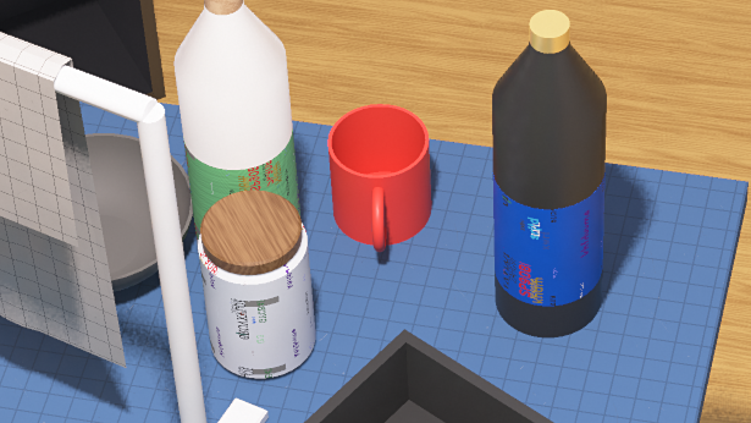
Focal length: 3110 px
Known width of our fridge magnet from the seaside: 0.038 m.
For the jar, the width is 0.09 m.
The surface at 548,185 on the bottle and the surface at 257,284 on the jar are 0.24 m apart.
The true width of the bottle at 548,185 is 0.09 m.
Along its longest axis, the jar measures 0.16 m.
